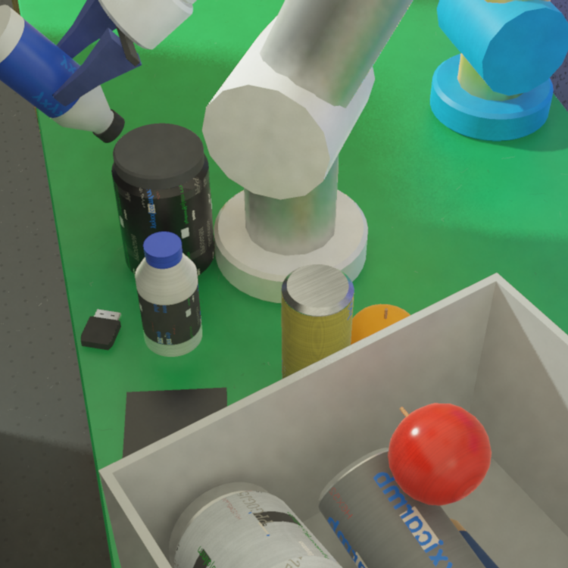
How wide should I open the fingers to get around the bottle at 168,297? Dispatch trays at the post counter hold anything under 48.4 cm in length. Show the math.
Depth ~ 83.4 cm
Endpoints: (137, 297), (198, 290)
Apparent span = sqrt((198 - 137)**2 + (297 - 290)**2) = 61 px
Focal length ~ 1020 px
True span = depth * apparent span / focal length = 83.4 * 61 / 1020 = 5.0 cm
